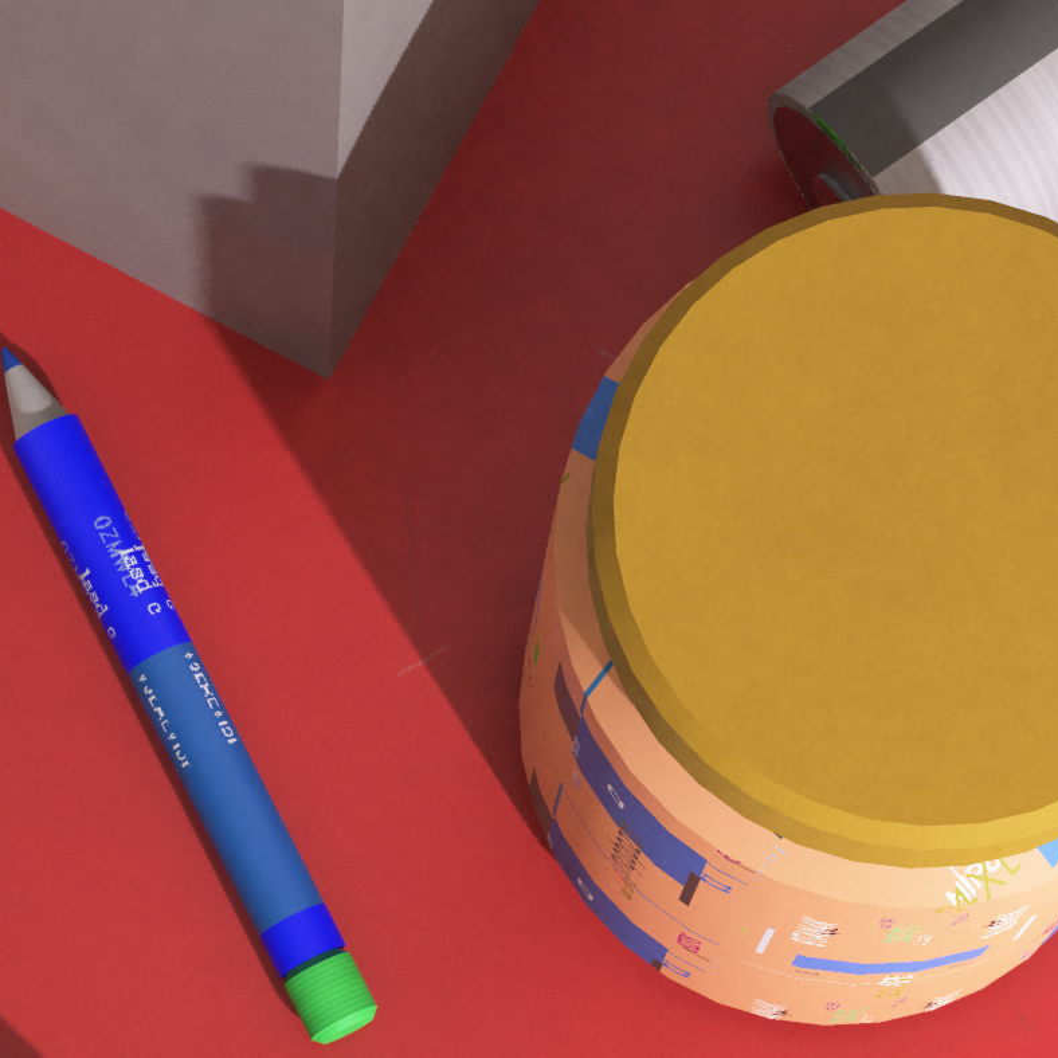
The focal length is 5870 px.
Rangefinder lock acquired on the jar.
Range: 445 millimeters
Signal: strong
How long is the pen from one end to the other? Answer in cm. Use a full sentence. Along its longest axis, the pen measures 7 cm.
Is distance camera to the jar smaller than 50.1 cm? Yes
